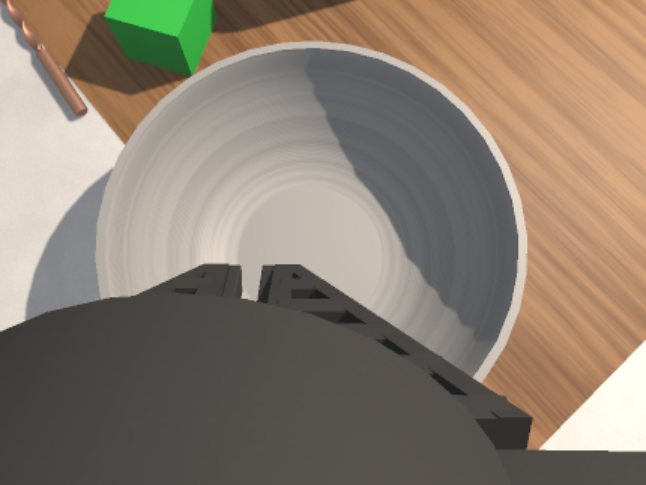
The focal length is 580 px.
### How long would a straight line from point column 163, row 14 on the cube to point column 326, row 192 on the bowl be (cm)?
10.2

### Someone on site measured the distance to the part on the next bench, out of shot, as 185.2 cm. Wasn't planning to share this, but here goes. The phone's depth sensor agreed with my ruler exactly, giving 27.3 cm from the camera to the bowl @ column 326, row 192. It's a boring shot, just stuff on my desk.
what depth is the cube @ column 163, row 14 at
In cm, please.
25.7

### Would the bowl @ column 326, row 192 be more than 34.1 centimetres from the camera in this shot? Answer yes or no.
No

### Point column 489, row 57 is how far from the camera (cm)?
29.6

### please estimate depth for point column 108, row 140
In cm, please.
28.1

